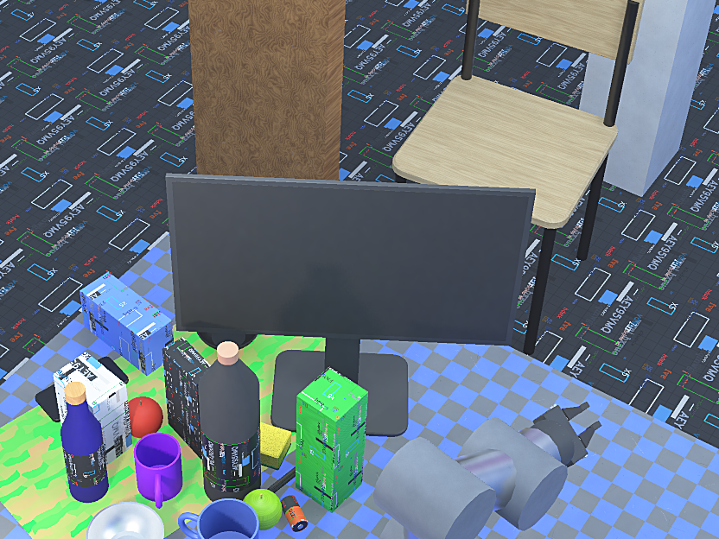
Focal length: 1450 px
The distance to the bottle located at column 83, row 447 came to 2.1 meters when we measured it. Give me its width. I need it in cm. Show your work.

Depth: about 210.0 cm (from the question)
Opposite edges: (62, 444), (102, 439)
Size in pixels = sqrt((102 - 62)^2 + (444 - 439)^2) = 40 px
Physical size = depth * size in pixels / focal length = 210.0 * 40 / 1450 = 5.8 cm
